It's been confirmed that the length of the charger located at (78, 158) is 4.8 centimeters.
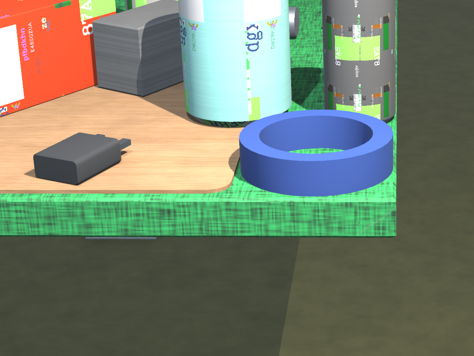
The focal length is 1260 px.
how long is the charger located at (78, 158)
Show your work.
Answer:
Real size = 4.8 cm (as stated)
Answer: 4.8 cm
